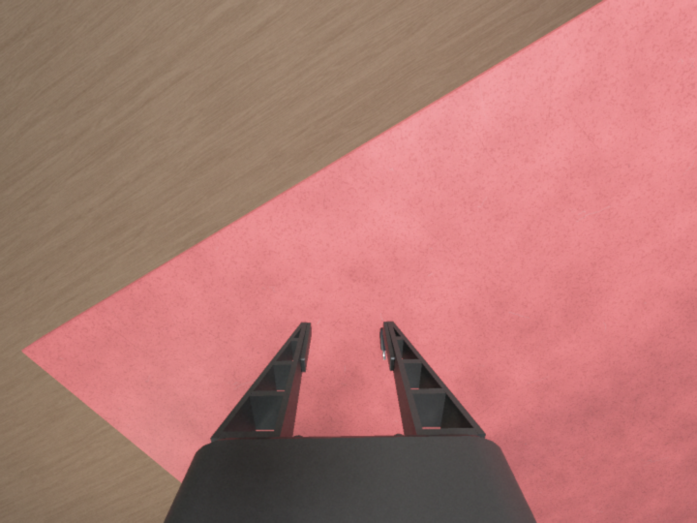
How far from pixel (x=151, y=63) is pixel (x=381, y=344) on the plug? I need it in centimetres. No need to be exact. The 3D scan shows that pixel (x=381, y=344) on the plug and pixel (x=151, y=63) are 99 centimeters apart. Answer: According to the information above, 99 centimeters.
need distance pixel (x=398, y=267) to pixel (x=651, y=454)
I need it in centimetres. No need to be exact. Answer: It comes to 46 centimeters.
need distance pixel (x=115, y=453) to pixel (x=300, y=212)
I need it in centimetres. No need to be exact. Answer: Straight line: 177 centimeters.
